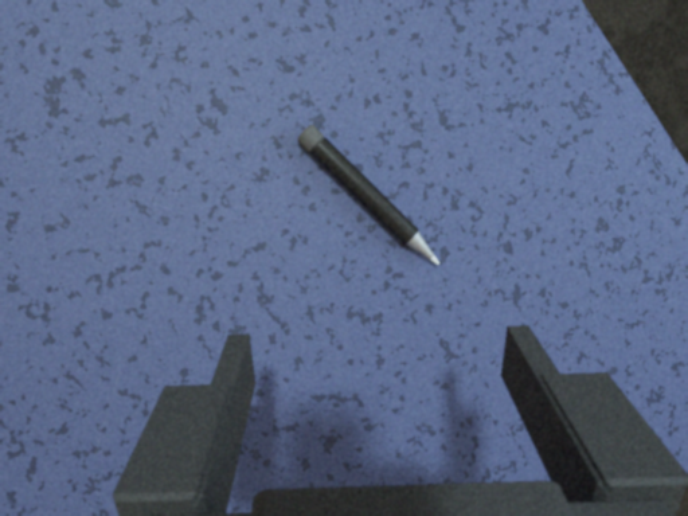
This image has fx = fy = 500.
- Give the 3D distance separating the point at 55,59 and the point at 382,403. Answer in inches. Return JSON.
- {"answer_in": 8.3}
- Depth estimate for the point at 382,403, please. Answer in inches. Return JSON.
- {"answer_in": 9.5}
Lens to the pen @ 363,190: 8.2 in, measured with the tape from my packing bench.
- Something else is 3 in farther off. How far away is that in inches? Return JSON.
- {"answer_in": 11.2}
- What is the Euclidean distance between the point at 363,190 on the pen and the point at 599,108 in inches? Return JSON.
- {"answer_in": 5}
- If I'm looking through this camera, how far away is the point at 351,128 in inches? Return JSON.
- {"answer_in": 8.5}
